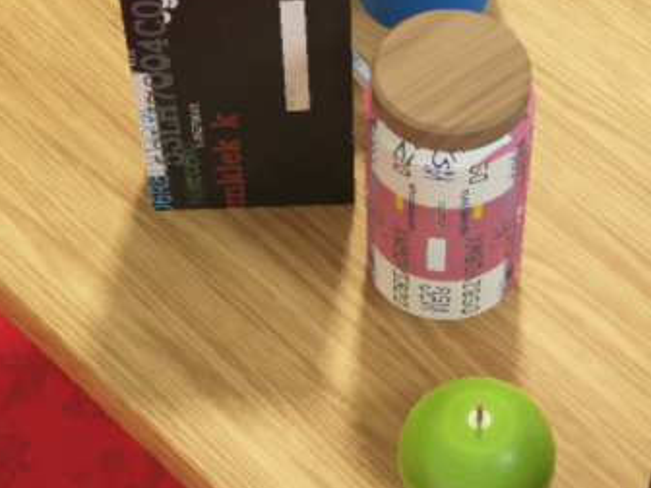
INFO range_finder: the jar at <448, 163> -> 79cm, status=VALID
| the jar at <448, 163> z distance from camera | 79cm |
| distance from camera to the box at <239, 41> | 82.7cm |
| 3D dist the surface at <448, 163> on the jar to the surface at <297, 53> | 8.7cm |
